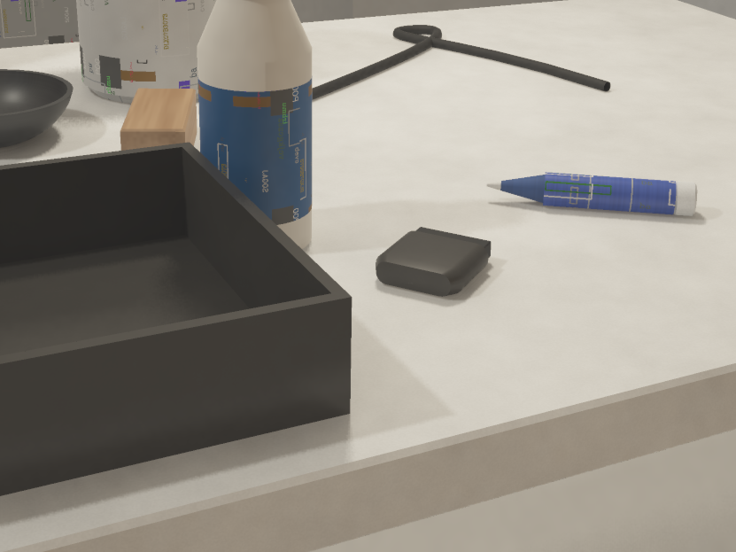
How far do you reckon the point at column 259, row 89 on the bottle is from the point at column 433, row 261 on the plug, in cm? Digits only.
10
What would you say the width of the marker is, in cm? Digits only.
1.6
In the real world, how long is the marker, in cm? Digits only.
10
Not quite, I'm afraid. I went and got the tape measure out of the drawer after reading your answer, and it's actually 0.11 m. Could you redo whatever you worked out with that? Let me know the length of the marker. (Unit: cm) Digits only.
11
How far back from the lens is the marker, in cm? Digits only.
66
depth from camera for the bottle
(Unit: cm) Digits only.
56.4
